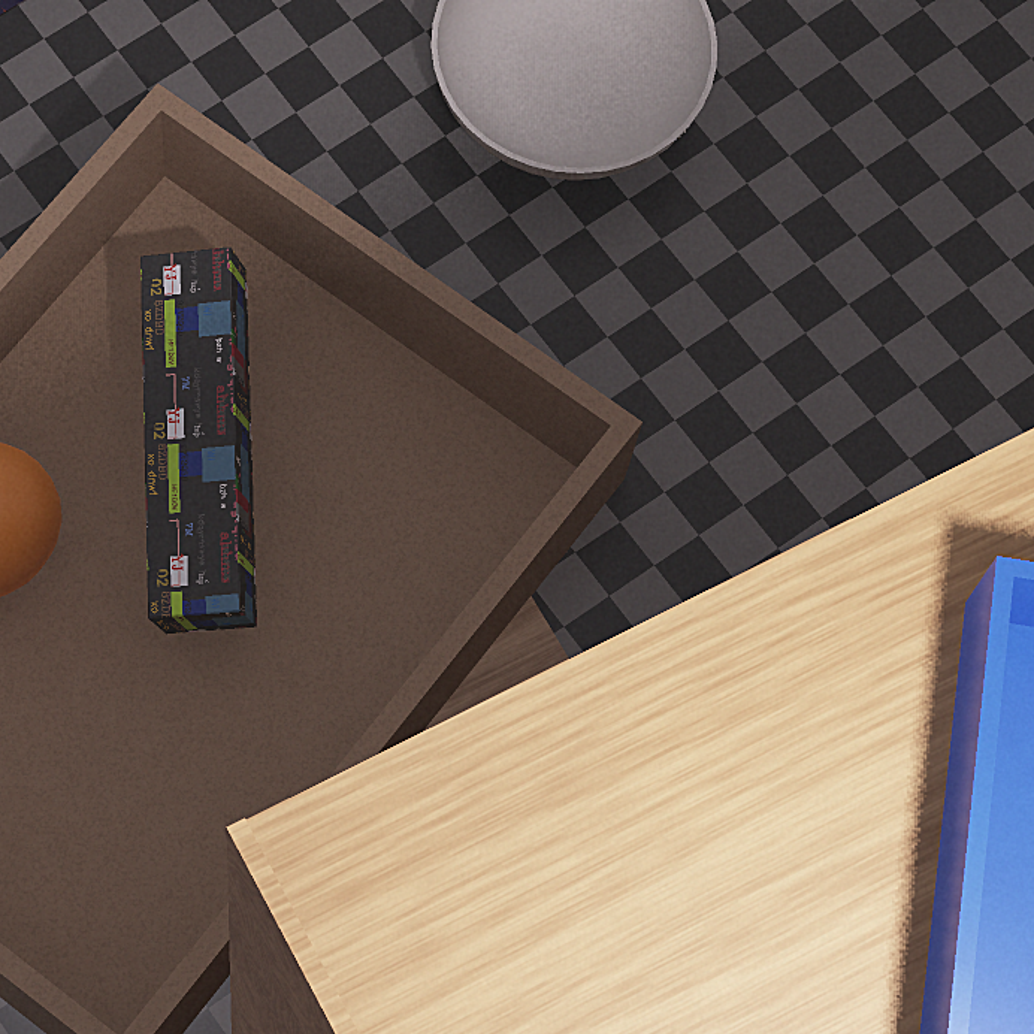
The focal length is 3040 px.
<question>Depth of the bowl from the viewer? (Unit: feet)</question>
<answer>about 5.3 feet</answer>
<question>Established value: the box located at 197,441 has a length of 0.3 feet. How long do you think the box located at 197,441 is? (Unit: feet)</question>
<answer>0.3 feet</answer>
